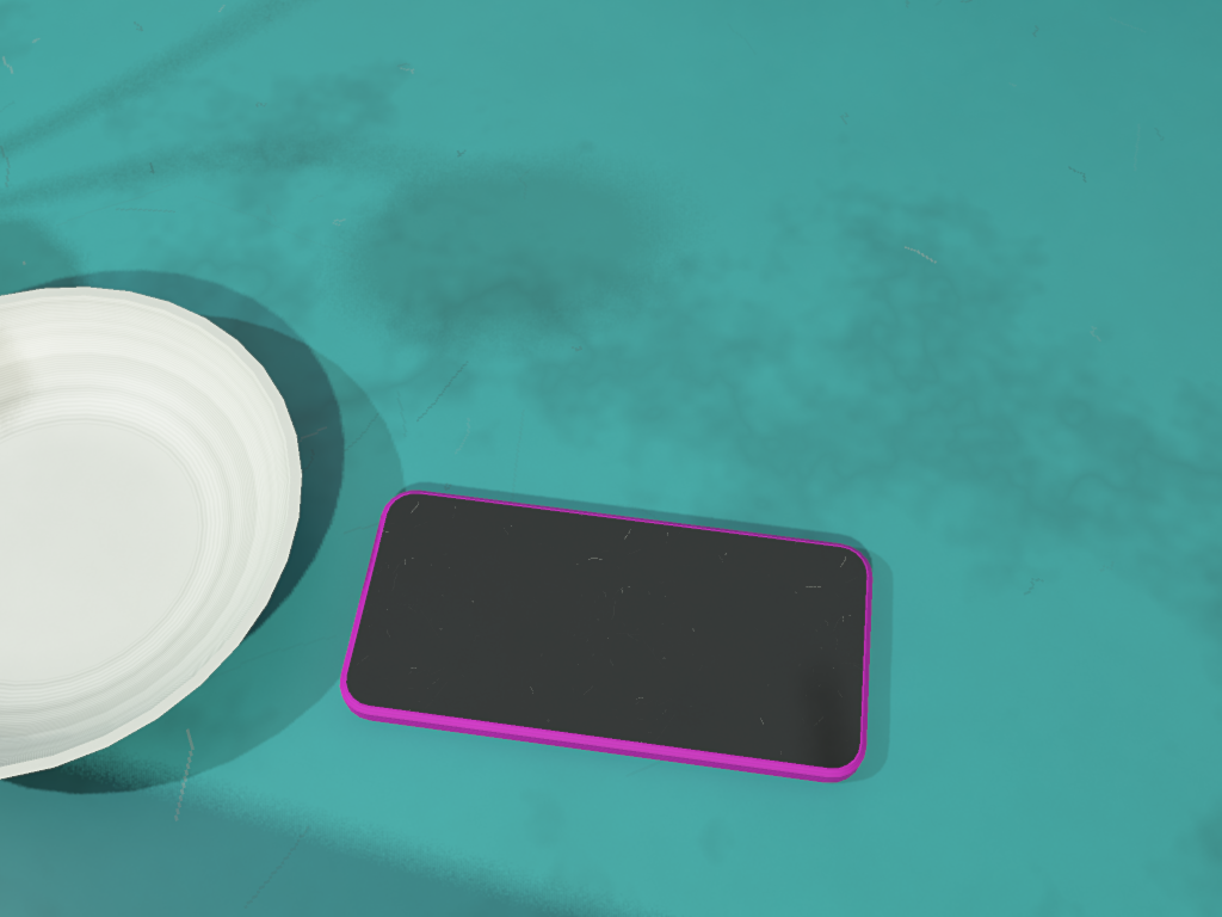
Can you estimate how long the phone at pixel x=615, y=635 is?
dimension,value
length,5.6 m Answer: That 5.6 m doesn't fit this picture. I'd estimate 5.6 inches.
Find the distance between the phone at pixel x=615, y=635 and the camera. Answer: About 14 inches
